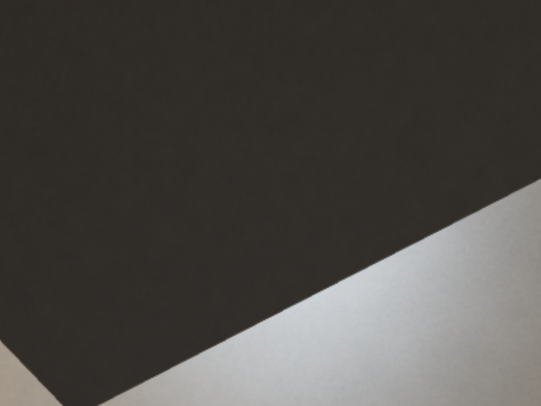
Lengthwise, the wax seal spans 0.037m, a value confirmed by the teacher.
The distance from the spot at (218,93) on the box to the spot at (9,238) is 0.037m.
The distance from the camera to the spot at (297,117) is 0.155m.
